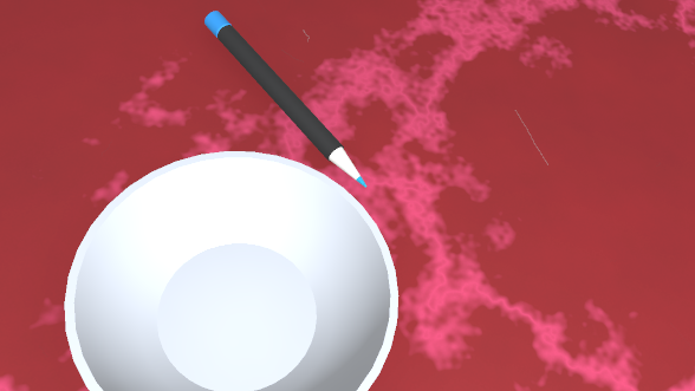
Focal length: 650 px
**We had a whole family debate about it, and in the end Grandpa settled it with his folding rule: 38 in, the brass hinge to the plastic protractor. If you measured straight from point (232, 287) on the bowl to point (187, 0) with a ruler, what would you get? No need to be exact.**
6 in

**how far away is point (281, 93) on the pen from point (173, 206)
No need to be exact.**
3 in

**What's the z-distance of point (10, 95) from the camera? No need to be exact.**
11 in

